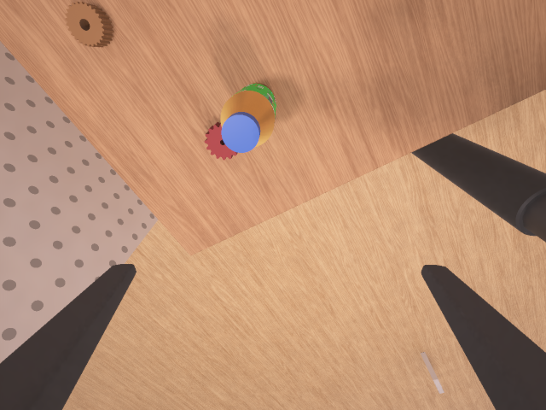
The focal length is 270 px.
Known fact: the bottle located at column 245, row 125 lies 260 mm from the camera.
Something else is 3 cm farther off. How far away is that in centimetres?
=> 29
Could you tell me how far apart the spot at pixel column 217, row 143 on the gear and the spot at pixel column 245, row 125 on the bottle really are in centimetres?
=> 20.8
